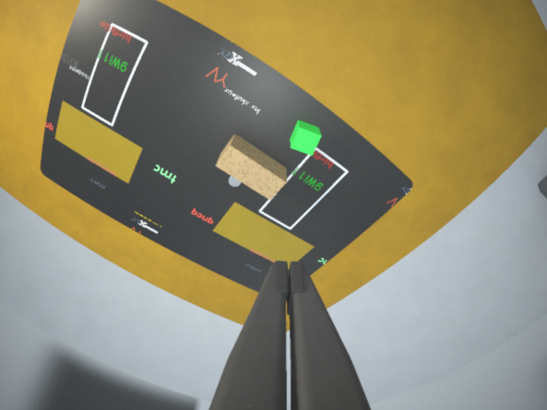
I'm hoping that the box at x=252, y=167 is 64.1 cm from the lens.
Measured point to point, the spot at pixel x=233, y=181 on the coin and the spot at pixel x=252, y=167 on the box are 6.8 cm apart.
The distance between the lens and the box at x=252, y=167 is 34.7 cm.
